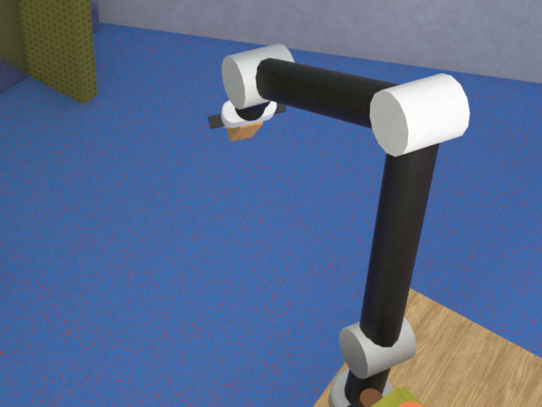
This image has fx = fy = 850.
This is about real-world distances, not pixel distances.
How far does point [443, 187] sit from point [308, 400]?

3.3 ft

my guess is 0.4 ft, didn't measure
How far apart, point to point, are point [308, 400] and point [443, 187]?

3.3 ft

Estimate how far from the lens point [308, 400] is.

7.8 ft

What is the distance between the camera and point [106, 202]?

9.3 ft

